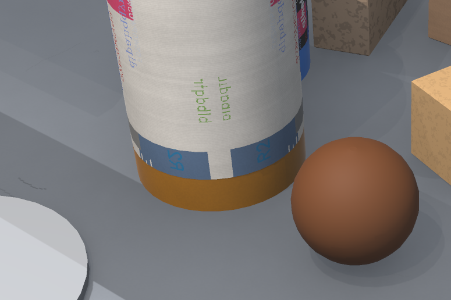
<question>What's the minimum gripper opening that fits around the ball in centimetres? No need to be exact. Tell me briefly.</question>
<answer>4 cm wide.</answer>
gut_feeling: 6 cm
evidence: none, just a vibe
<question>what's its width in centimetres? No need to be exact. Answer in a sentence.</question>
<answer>It's about 4 cm across.</answer>
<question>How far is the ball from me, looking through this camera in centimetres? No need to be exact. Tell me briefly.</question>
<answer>Depth: 37 cm.</answer>
